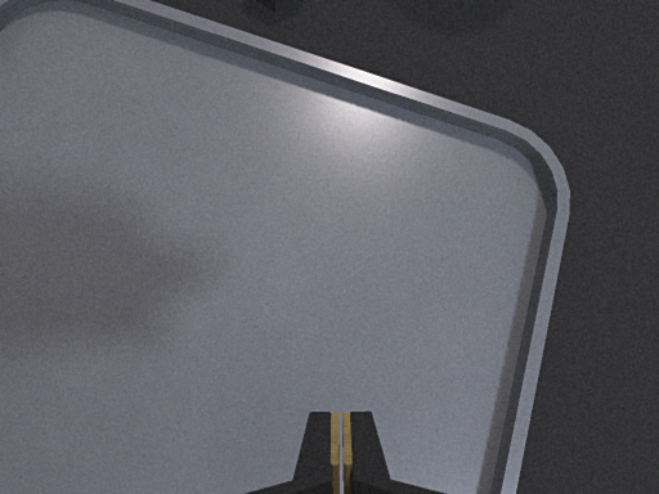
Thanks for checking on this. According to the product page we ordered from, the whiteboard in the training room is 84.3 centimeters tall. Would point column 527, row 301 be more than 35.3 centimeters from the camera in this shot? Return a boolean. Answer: false
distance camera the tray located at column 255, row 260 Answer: Somewhere near 22.6 centimeters.
